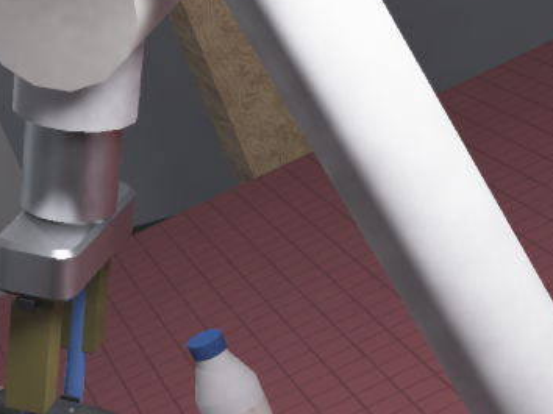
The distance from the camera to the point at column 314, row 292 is 193 centimeters.
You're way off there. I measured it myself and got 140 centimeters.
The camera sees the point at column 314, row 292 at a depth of 140 centimeters.
